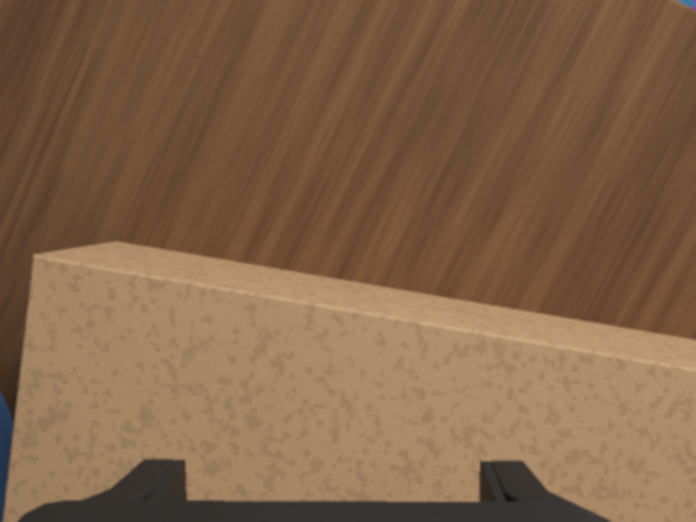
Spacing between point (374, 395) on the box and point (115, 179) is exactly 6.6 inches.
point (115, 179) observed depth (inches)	13
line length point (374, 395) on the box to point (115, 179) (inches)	6.6
